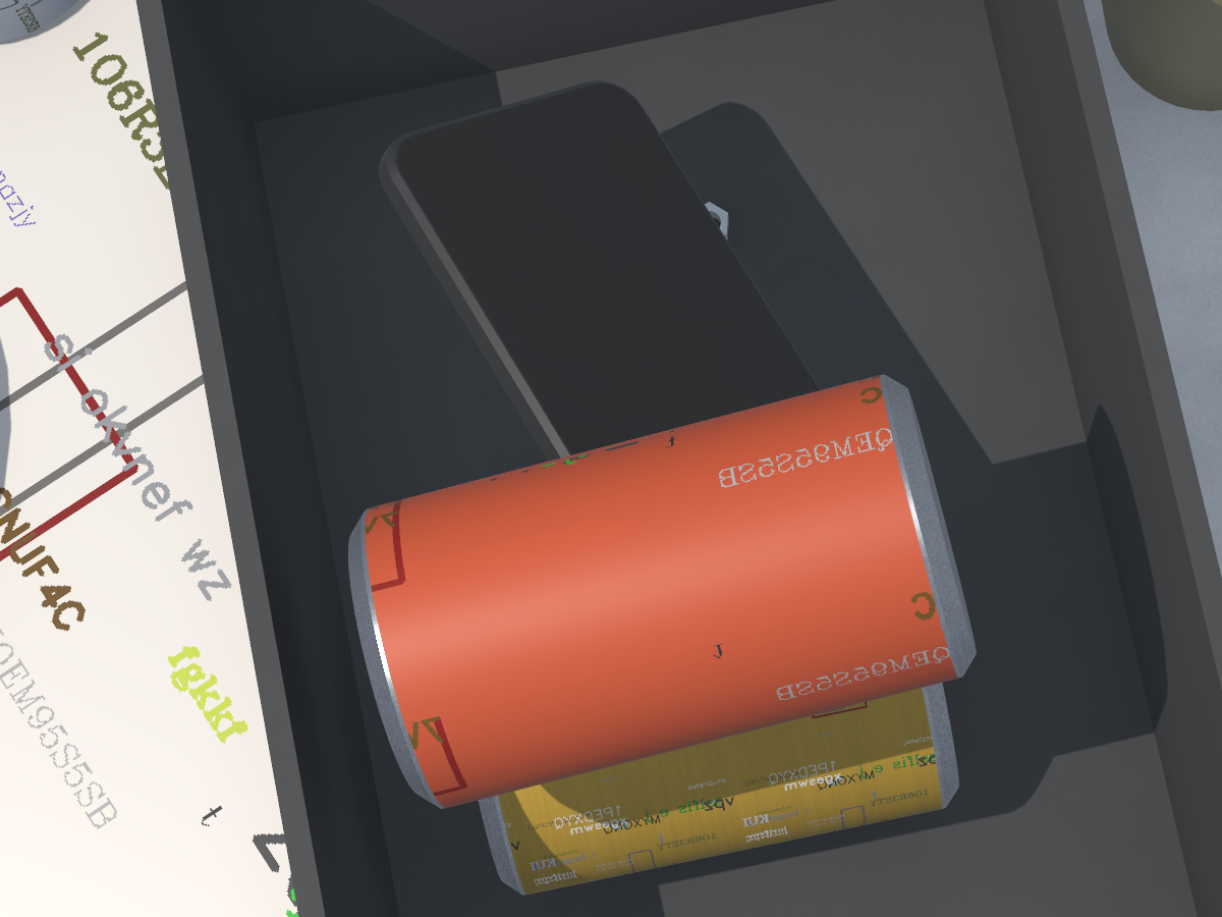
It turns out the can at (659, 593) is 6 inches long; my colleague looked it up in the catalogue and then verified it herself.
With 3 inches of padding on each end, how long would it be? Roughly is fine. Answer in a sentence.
That would be 12 inches.
